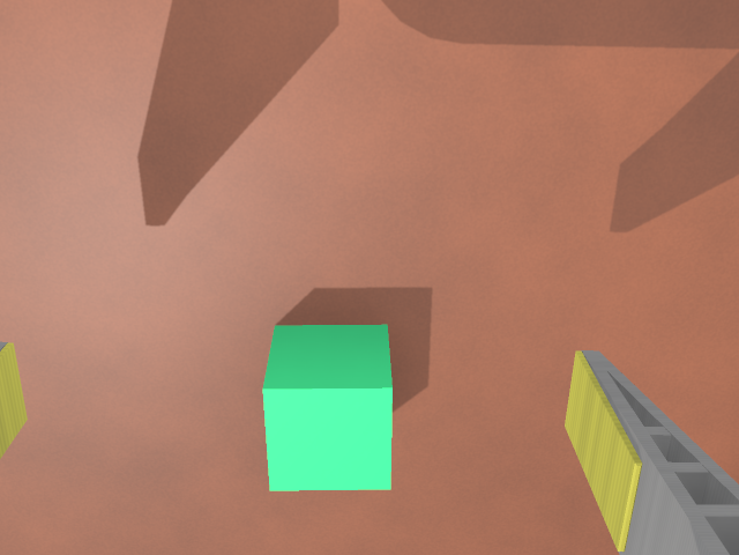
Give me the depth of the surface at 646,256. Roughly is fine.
19 cm.

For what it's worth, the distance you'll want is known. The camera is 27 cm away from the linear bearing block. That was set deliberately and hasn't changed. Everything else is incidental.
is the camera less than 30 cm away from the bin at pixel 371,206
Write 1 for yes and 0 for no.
1

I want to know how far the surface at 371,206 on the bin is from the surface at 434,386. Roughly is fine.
5 cm.

